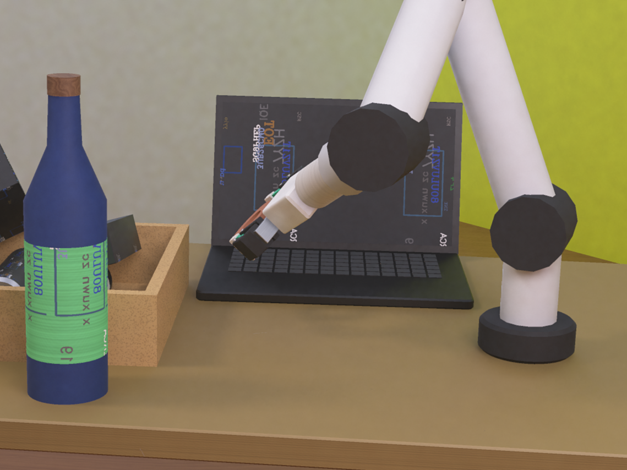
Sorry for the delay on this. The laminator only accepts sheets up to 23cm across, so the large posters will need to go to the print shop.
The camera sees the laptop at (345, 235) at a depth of 181cm.
